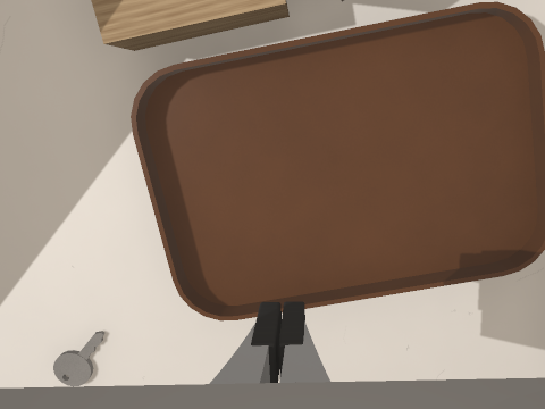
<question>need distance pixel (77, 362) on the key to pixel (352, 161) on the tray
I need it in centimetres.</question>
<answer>roughly 18.9 cm</answer>
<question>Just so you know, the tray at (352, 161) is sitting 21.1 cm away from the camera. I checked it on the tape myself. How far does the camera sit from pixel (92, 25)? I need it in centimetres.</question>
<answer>roughly 20.8 cm</answer>
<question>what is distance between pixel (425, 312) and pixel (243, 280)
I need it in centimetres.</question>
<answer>roughly 9.3 cm</answer>
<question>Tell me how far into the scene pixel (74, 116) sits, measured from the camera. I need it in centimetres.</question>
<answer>roughly 21.9 cm</answer>
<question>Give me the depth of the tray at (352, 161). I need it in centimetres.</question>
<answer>21.1 cm</answer>
